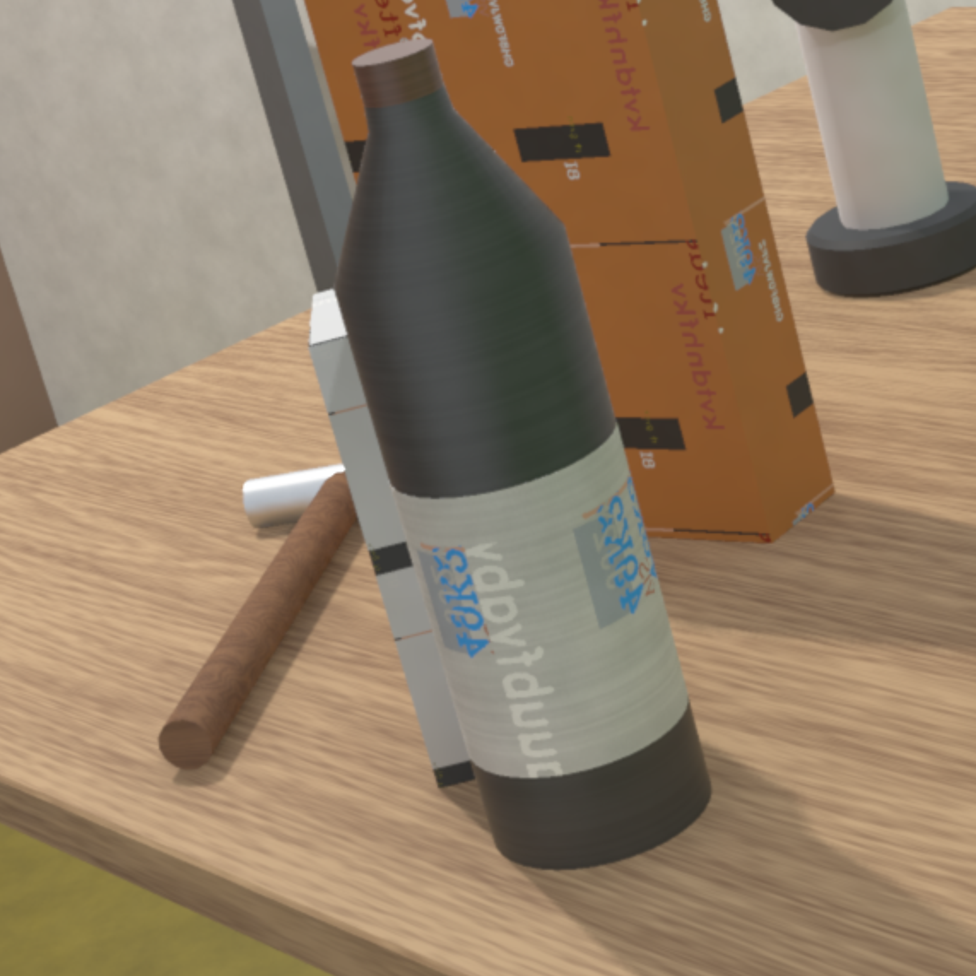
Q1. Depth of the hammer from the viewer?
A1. Roughly 1.327 m

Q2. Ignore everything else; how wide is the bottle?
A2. Roughly 0.086 m

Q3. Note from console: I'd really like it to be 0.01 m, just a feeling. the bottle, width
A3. Roughly 0.086 m

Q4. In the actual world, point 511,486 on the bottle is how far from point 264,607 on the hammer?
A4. Roughly 0.35 m

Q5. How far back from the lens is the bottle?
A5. Roughly 1.001 m

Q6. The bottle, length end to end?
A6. Roughly 0.316 m

